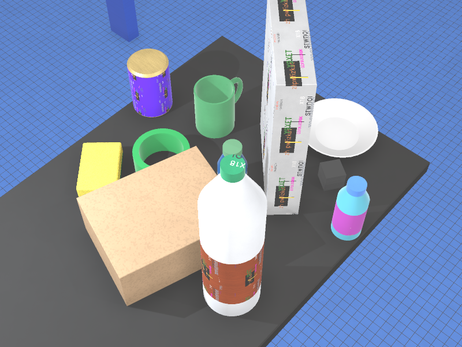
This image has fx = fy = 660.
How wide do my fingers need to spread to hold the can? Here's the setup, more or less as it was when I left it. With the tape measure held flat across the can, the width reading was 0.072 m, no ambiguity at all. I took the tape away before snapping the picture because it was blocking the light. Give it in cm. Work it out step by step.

Physical size = 7.2 cm, as given
So the width is 7.2 cm.
